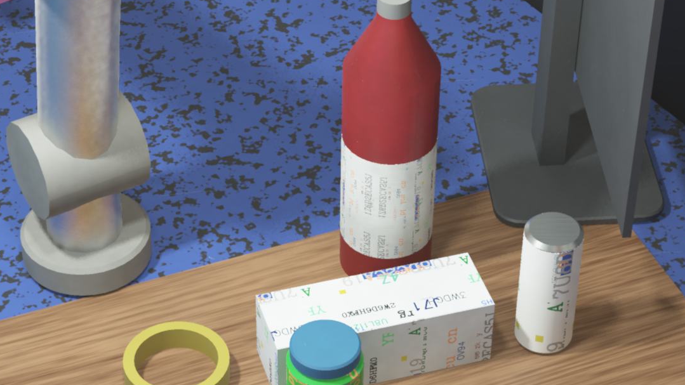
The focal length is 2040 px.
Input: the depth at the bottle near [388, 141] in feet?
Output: About 6ft
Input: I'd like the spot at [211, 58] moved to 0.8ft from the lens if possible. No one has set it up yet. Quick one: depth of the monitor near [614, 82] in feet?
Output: About 5.9ft
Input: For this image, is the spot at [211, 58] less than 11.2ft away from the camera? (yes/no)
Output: Yes
